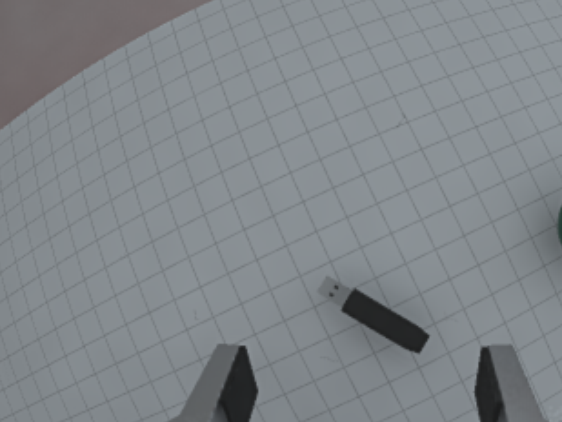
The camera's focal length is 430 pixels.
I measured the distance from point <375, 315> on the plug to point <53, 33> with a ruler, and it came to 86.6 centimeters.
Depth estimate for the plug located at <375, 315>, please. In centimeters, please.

22.4 centimeters

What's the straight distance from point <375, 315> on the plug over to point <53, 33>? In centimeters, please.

86.6 centimeters

